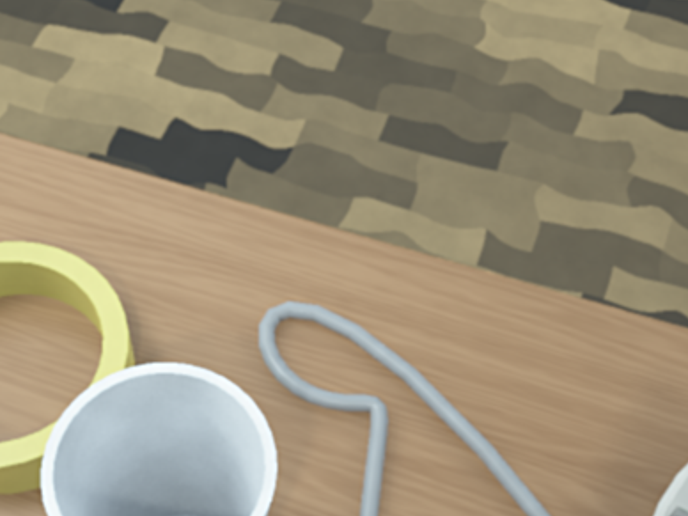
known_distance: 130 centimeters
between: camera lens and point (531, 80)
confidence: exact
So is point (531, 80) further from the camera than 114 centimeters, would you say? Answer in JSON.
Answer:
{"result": true}
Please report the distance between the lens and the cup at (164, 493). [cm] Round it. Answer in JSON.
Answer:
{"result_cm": 31}
